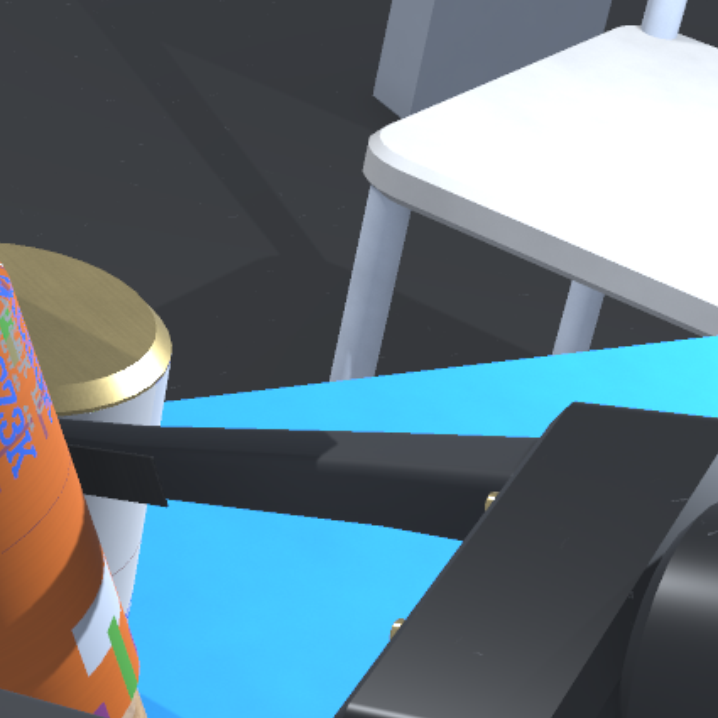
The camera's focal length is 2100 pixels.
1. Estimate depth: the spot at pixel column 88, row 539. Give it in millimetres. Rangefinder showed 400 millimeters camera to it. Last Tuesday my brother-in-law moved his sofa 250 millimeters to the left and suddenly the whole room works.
Depth: 400 millimeters.
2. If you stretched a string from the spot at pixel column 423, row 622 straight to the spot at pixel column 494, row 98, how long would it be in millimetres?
1115 millimeters
